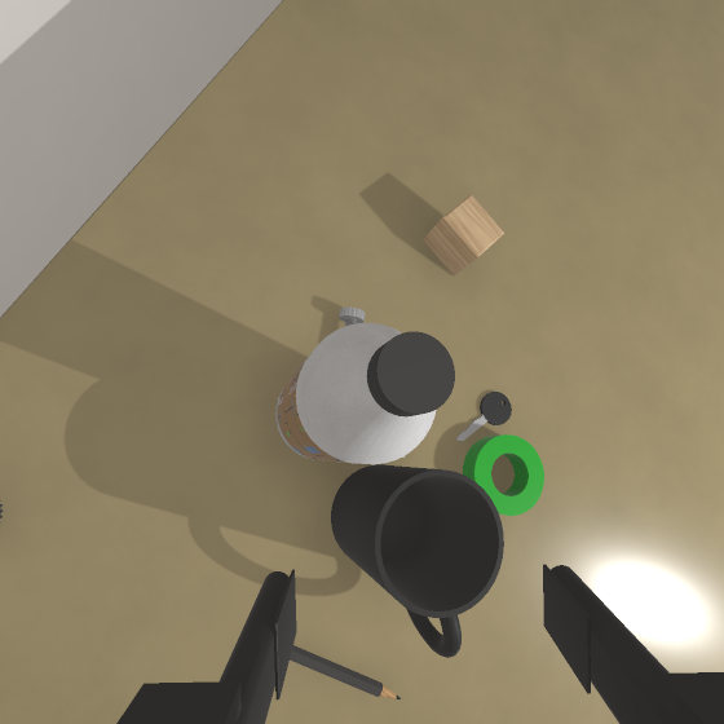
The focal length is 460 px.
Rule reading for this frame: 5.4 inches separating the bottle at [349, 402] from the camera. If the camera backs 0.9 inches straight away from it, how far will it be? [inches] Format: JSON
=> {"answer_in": 6.3}
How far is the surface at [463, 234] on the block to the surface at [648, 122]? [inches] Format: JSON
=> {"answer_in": 8.9}
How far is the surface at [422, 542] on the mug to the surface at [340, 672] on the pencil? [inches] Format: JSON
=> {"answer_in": 2.8}
